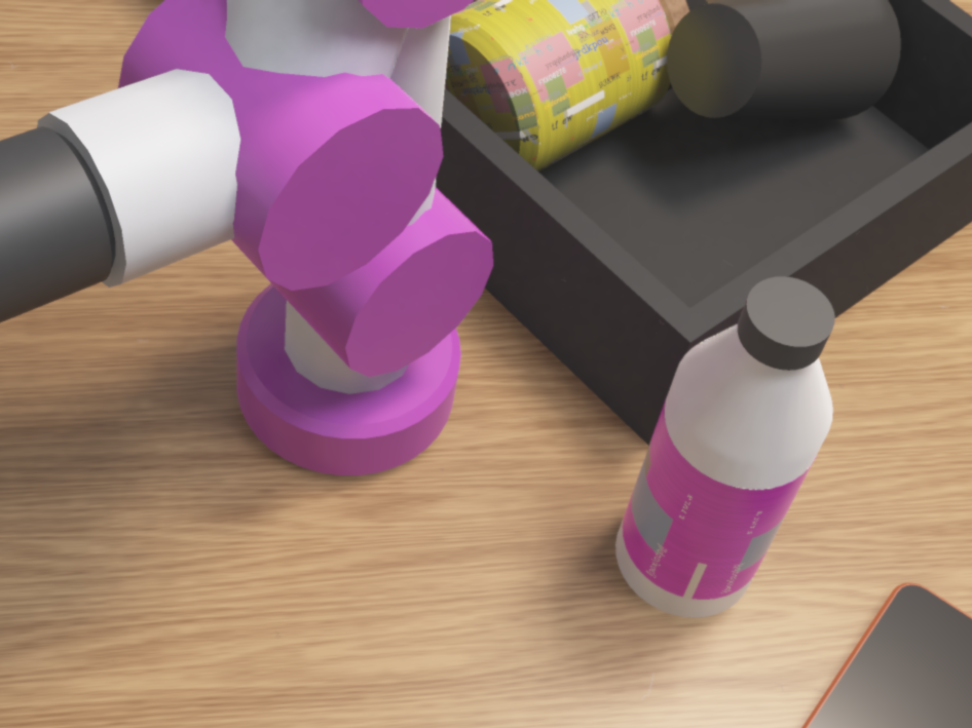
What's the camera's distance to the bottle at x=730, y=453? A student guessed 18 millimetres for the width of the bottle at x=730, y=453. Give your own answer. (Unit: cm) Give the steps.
True size ≈ 5.6 cm
Opposite edges: (662, 410), (802, 480)
Apparent size = √((802 - 662)² + (480 - 410)²) = 157 px
Focal length ≈ 1600 px
Depth = focal length · true size / apparent size = 1600 · 5.6 / 157 = 57.1 cm
